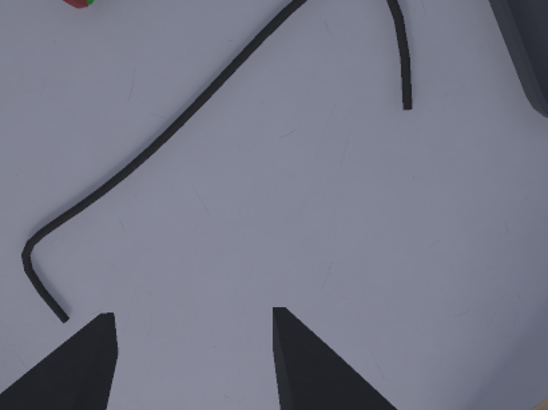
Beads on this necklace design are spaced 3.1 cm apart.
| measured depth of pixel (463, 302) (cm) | 34.7 |
